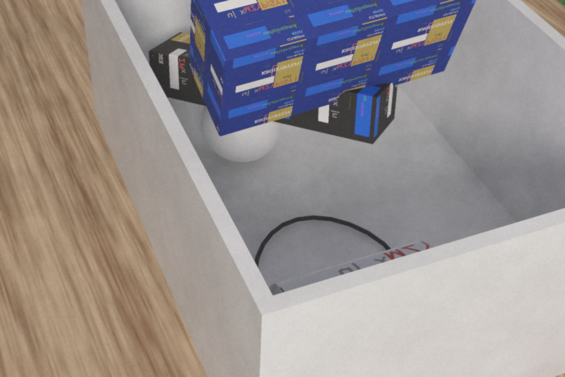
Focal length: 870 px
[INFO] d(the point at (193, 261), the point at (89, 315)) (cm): 13.1
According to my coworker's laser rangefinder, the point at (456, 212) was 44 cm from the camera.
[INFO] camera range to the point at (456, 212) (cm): 44
